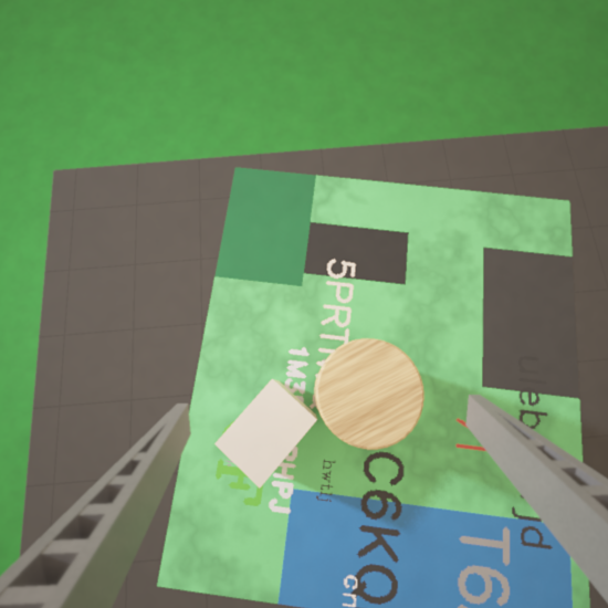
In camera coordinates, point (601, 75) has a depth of 138 centimeters.
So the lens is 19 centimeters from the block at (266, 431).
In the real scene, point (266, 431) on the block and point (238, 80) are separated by 152 centimeters, point to point.
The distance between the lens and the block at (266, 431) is 19 centimeters.
